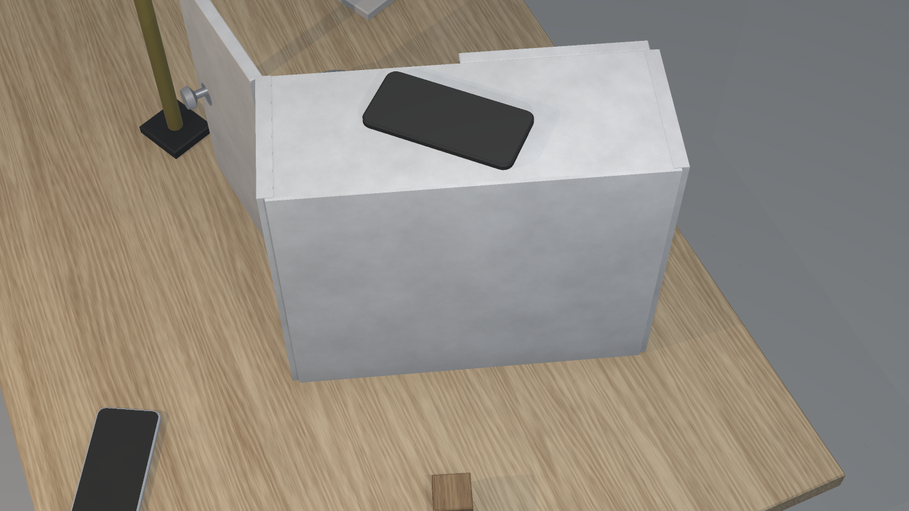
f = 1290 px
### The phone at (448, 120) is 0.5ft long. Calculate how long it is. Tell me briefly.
The overall length of the phone at (448, 120) works out to 0.5ft.

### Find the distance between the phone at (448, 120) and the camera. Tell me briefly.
Seen from the camera, the phone at (448, 120) lies at a depth of 4ft.

